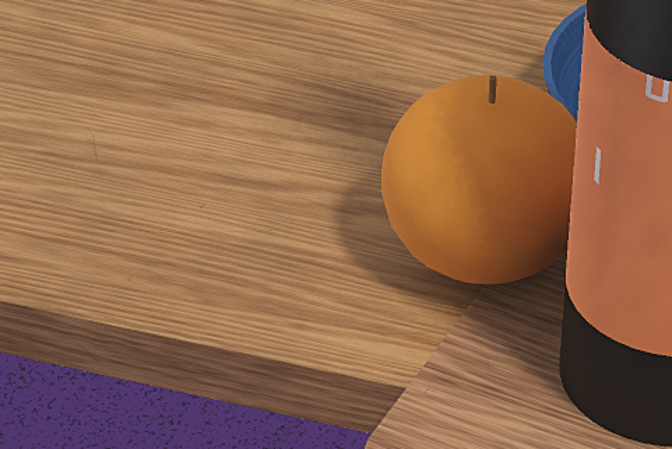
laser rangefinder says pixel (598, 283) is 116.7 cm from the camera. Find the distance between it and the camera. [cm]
116.7

